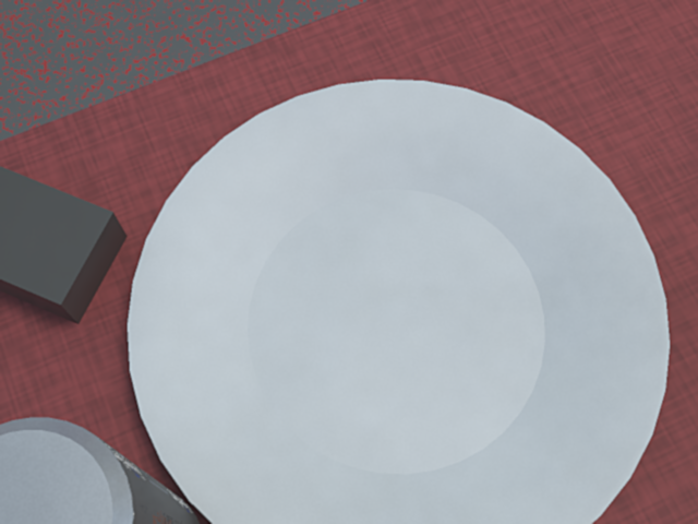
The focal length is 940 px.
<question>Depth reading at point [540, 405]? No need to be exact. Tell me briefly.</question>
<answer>About 37 cm from the camera.</answer>
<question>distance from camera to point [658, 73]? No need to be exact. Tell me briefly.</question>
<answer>It's roughly 43 cm from the lens.</answer>
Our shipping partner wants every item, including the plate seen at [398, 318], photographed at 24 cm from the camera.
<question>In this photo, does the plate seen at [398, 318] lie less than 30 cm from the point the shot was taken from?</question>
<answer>nope</answer>
